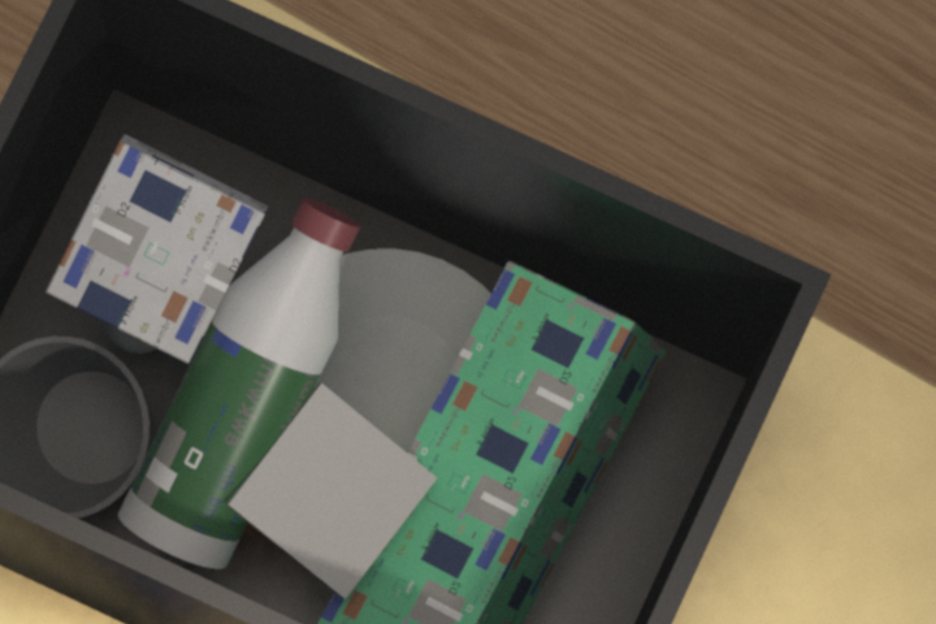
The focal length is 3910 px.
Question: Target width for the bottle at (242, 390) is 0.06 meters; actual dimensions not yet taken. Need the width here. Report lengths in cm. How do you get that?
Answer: Depth ≈ 184.7 cm
Edge pixels: (196, 354), (302, 406)
Size in the image = sqrt((302 - 196)^2 + (406 - 354)^2) = 118 px
True size = depth * size in the image / focal length = 184.7 * 118 / 3910 = 5.6 cm
